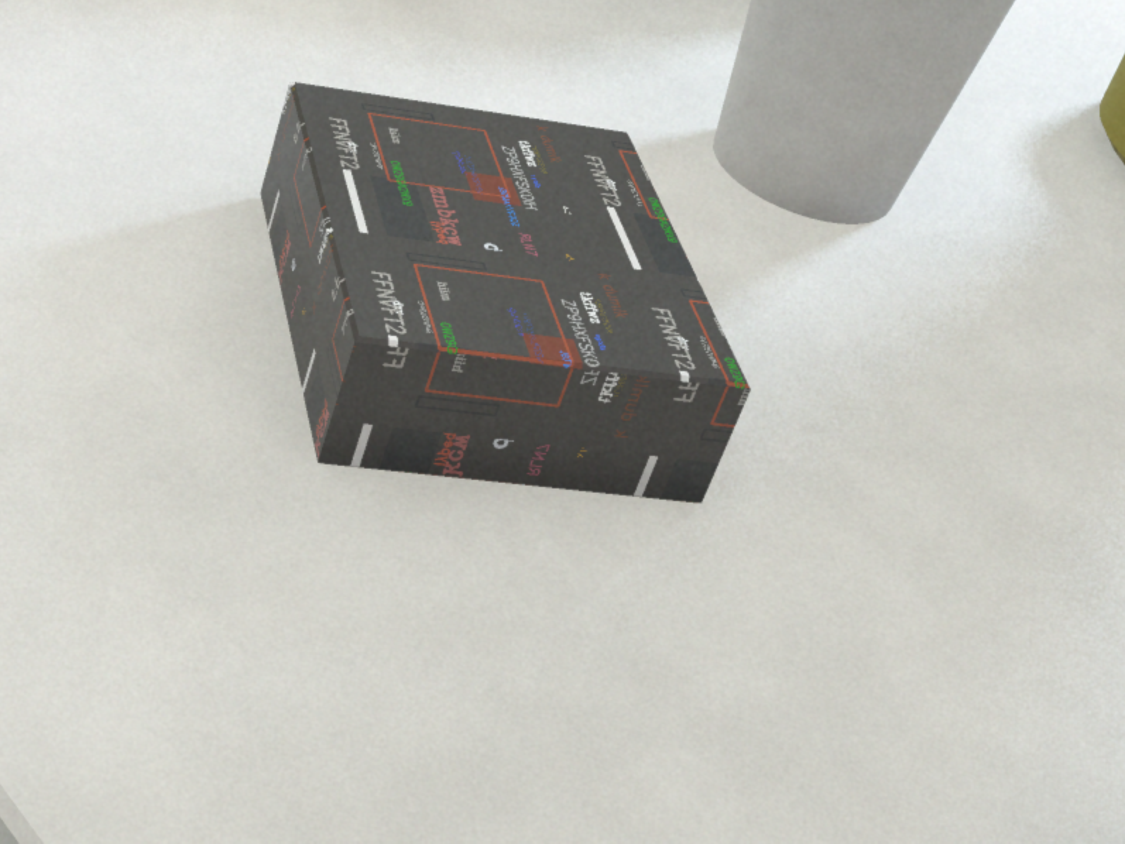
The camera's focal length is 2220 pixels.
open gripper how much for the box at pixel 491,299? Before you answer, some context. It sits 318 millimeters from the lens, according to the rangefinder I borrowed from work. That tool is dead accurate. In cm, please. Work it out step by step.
Distance = 31.8 cm (given)
Edge pixels: (277, 269), (714, 315)
Size in pixels = √((714 - 277)² + (315 - 269)²) = 439 px
True size = distance · size in pixels / focal length = 31.8 · 439 / 2220 = 6.3 cm
